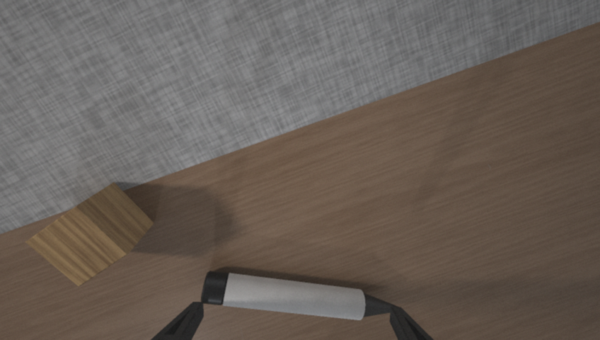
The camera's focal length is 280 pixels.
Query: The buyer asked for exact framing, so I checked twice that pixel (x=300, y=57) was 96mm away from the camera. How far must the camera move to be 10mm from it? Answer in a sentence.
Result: That comes to 86mm.
